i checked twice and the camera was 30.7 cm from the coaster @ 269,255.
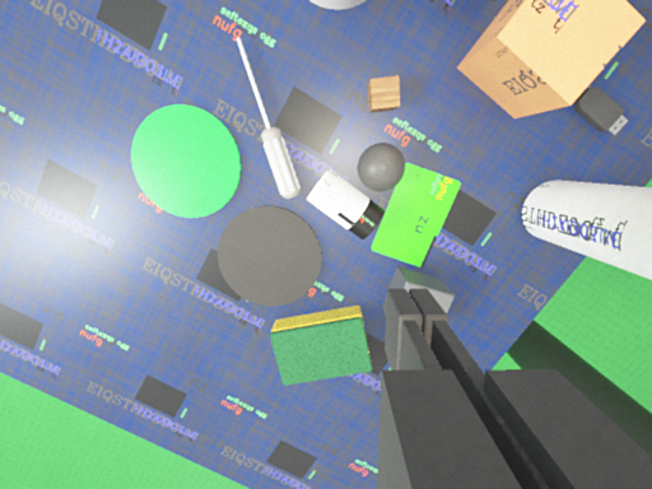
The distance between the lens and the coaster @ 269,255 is 30.7 cm.
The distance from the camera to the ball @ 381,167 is 24.9 cm.
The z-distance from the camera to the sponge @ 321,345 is 30.1 cm.
